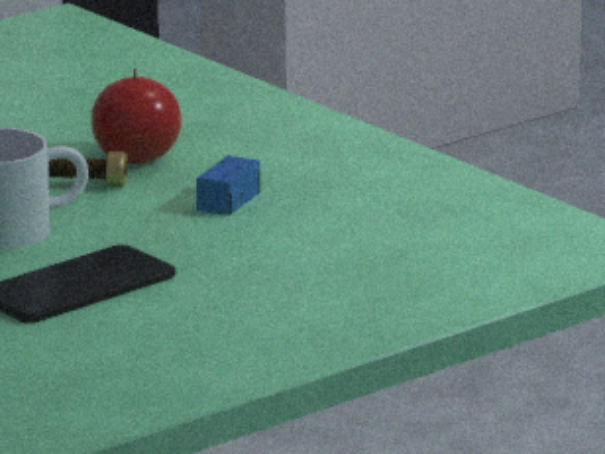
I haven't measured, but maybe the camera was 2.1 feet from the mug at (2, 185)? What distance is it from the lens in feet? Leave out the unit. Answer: 9
